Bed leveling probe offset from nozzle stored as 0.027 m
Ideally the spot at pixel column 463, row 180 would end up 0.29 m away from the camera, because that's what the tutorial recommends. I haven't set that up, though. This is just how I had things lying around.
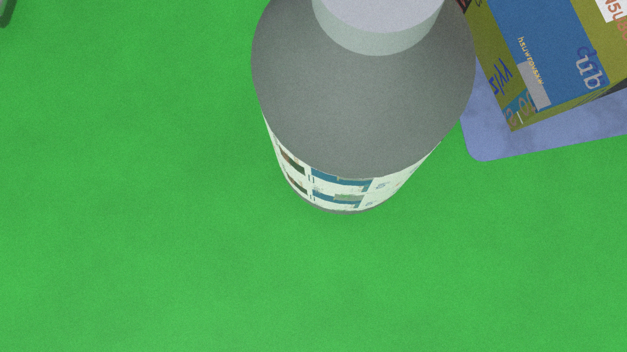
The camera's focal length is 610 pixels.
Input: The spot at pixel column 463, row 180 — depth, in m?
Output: About 0.299 m
